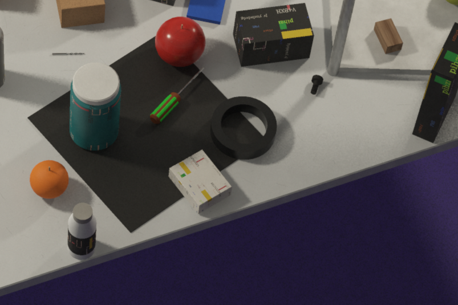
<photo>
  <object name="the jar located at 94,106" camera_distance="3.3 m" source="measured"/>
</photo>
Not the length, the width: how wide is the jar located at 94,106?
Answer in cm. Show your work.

Distance ≈ 330.0 cm (your figure)
Opposite edges: (70, 106), (120, 107)
Span in pixels = √((120 − 70)² + (107 − 106)²) = 50 px
Focal length ≈ 1960 px
True span = distance × span in pixels / focal length = 330.0 × 50 / 1960 = 8.4 cm
